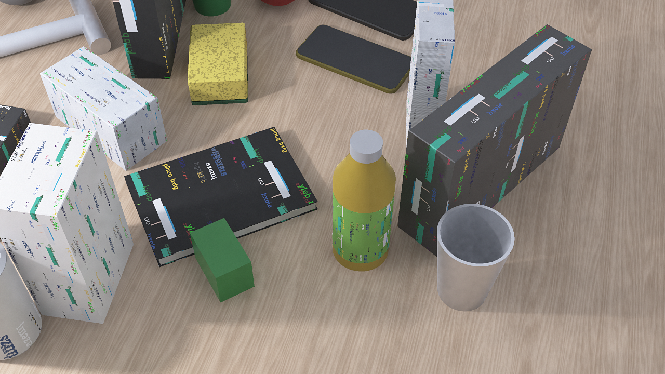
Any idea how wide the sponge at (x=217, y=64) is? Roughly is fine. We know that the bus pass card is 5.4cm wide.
7cm

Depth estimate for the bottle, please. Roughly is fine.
75cm

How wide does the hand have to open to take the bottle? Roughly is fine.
6cm

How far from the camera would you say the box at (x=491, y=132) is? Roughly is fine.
76cm

